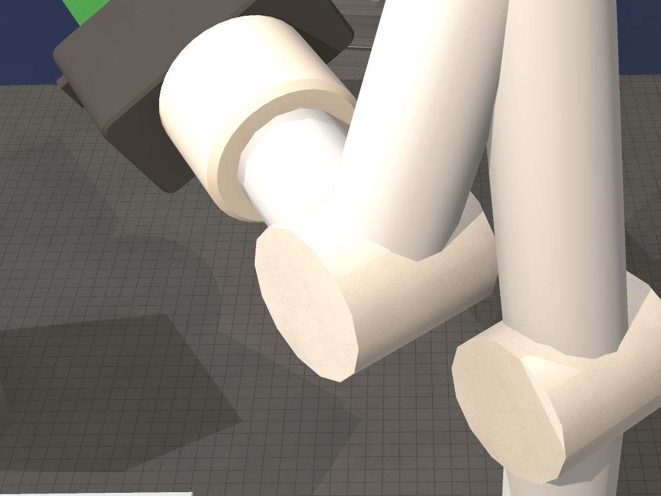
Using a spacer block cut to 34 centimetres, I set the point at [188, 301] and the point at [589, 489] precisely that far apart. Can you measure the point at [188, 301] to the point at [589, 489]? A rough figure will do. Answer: I get 34 centimetres.
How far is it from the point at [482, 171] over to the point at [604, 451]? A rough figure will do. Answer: Straight line: 40 centimetres.
